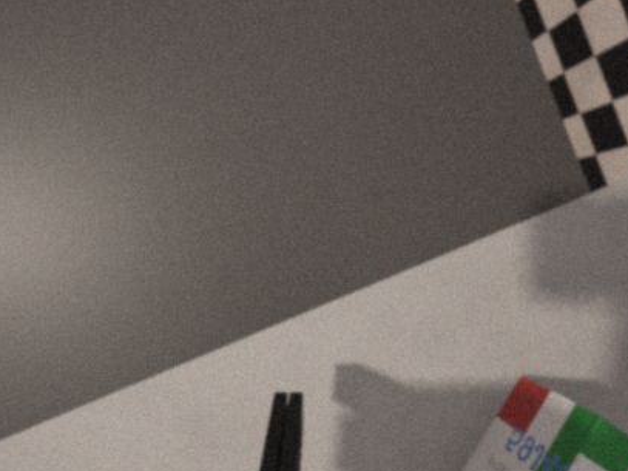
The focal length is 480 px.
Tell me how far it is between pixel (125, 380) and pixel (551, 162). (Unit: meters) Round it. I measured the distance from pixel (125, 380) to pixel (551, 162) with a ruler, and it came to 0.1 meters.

0.1 meters

